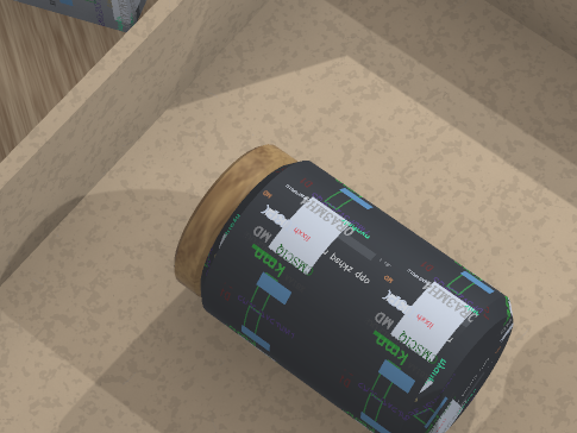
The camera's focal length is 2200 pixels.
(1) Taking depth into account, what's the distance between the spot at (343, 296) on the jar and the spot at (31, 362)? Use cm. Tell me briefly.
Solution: Just about 15.8 centimetres.
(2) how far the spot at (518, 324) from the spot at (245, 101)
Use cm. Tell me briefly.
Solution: approx 16.9 centimetres
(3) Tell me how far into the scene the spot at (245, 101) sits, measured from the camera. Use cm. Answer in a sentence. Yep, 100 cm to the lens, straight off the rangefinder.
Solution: You said it's 100 centimetres.
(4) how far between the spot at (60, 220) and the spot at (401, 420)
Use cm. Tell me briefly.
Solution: Straight line: 19.5 centimetres.
